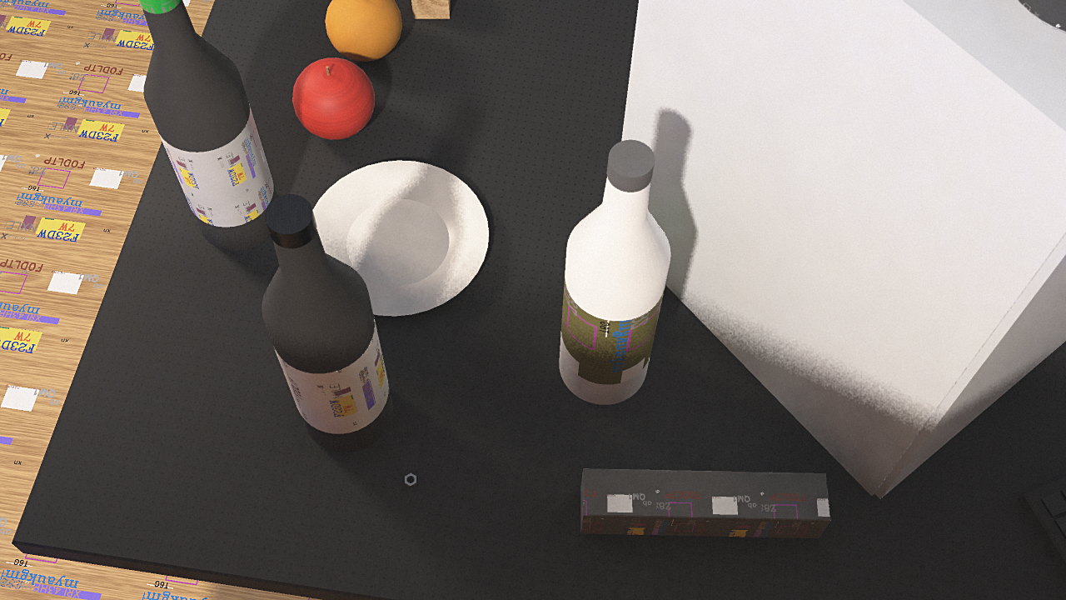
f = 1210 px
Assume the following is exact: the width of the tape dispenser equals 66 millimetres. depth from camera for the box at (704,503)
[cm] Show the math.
Actual size ≈ 5.2 cm
Edge pixels: (705, 535), (706, 471)
Apparent size = √((706 - 705)² + (535 - 471)²) = 64 px
Depth = focal length × actual size / apparent size = 1210 × 5.2 / 64 = 98.3 cm
